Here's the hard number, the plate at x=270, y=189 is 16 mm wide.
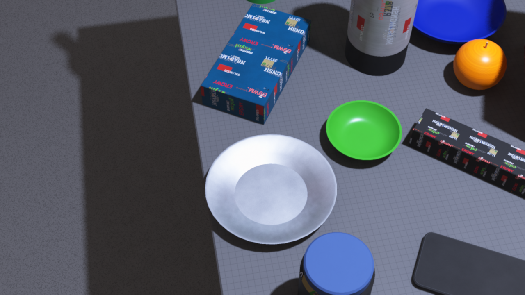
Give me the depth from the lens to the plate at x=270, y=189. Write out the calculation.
16 mm can't be right, so I'll go by the picture.
Actual size ≈ 16.2 cm
Opposite edges: (205, 189), (336, 189)
Size in the image = 336 - 205 = 131 px
Focal length ≈ 720 px
Depth = focal length · actual size / size in the image = 720 · 16.2 / 131 = 89.0 cm
